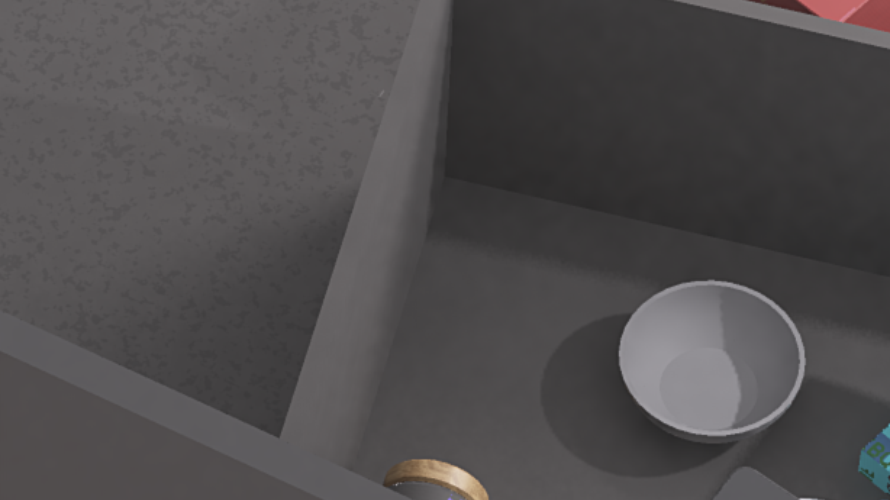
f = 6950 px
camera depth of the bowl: 4 m
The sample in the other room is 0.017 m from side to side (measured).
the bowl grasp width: 0.1 m
